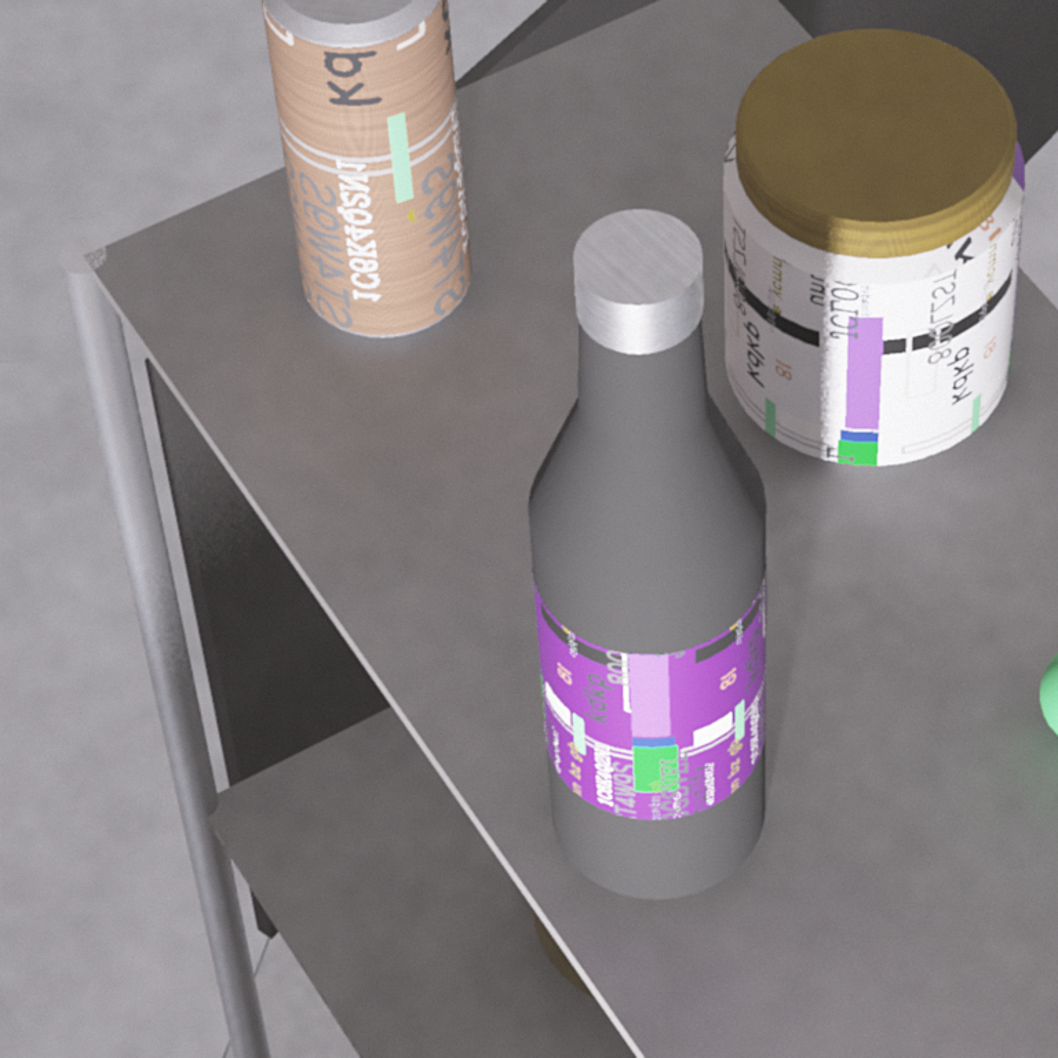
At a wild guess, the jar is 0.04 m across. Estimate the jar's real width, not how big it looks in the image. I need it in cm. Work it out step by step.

Depth: about 108.4 cm
Endpoints: (725, 247), (1020, 247)
Size in the image = 1020 - 725 = 295 px
Focal length: about 3750 px
Real size = depth * size in the image / focal length = 108.4 * 295 / 3750 = 8.5 cm
